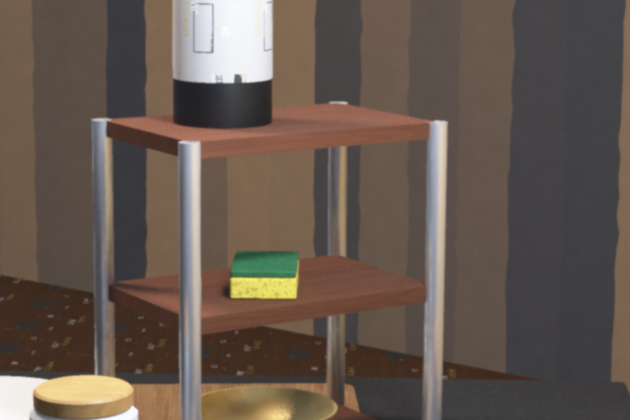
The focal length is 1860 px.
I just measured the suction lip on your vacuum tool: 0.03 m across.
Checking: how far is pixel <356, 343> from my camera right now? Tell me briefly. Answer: Close to 4.68 m.
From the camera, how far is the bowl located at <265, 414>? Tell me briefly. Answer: It's about 1.77 m away.
